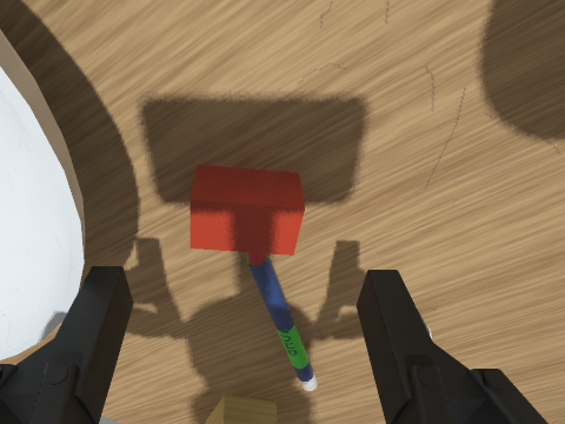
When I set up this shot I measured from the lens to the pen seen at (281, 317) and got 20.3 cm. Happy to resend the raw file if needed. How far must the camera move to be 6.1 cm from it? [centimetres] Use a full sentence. It works out to 14.2 cm.
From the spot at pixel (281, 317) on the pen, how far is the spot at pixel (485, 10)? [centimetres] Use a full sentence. The Euclidean distance from the spot at pixel (281, 317) on the pen to the spot at pixel (485, 10) measures 15.5 cm.
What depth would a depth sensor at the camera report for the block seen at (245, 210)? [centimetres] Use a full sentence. Relative to the camera, the block seen at (245, 210) sits at a depth of 13.8 cm.
